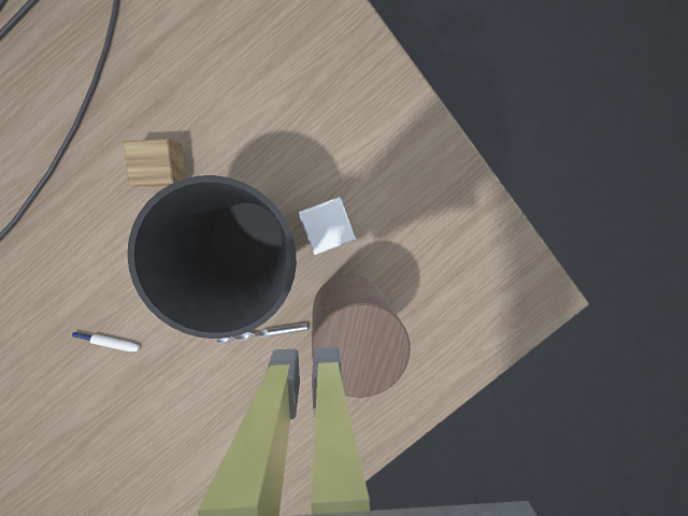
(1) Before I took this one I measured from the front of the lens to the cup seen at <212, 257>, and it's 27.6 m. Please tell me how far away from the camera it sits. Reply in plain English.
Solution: 27.6 m can't be right. It looks like about 27.6 centimeters.
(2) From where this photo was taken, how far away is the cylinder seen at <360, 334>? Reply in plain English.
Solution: The camera is 22.1 centimeters from the cylinder seen at <360, 334>.
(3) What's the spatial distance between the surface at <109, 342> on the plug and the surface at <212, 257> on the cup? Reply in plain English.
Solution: Around 10 centimeters, point to point.
